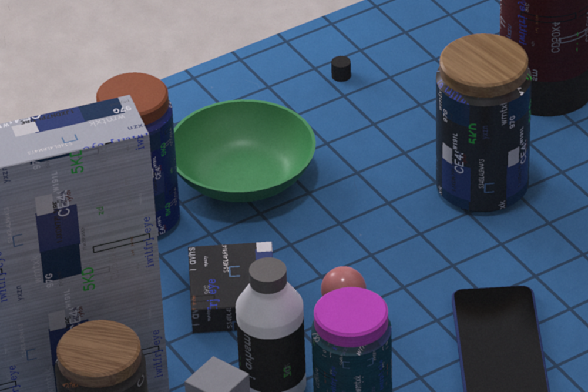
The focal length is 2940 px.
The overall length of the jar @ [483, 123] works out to 0.16 meters.
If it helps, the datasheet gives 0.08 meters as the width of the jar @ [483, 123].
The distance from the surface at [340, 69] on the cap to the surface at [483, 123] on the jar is 0.25 meters.
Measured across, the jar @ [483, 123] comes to 0.08 meters.
